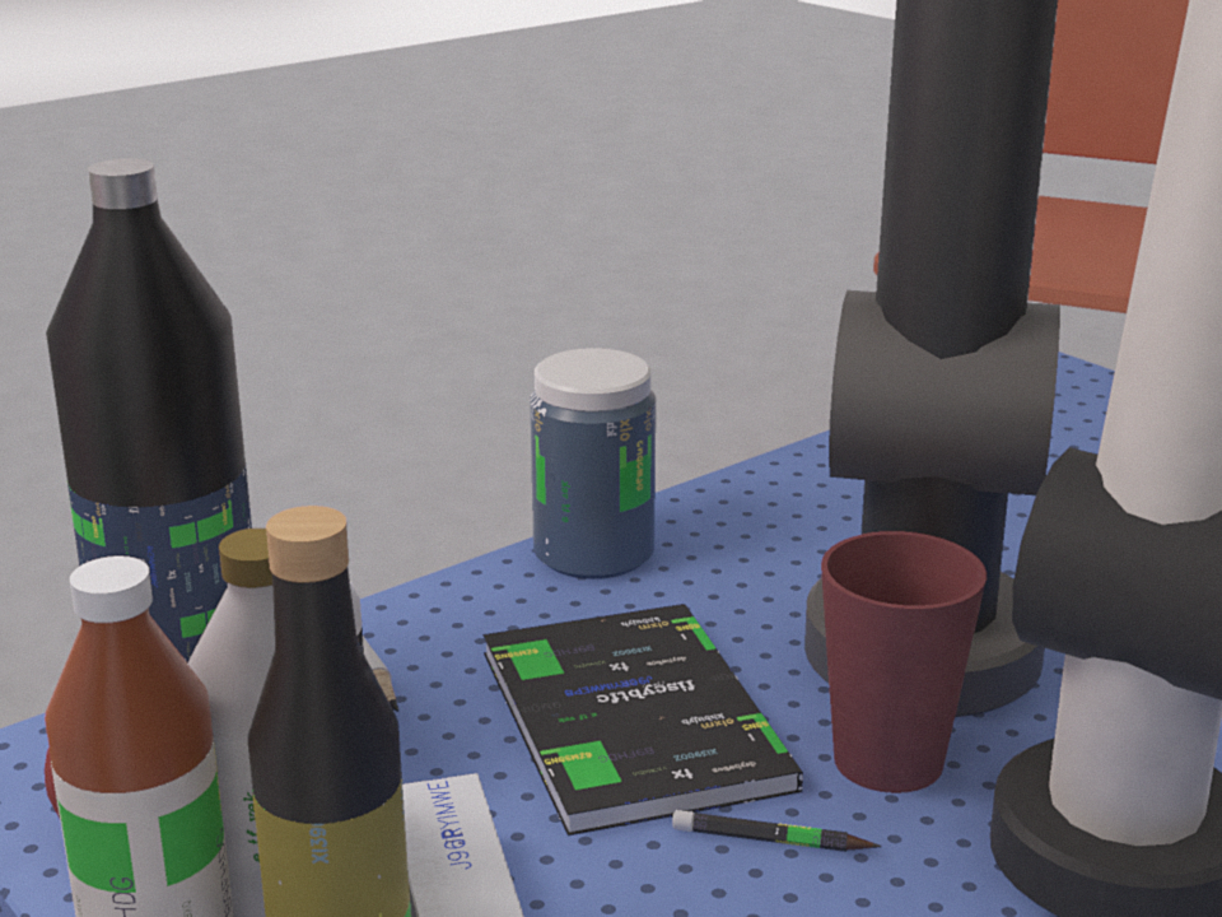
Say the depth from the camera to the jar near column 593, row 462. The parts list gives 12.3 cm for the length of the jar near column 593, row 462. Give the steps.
Physical size = 12.3 cm (from the question)
Opposite edges: (593, 349), (593, 578)
Apparent size = 578 − 349 = 229 px
Focal length ≈ 1760 px
Depth = focal length × physical size / apparent size = 1760 × 12.3 / 229 = 94.5 cm
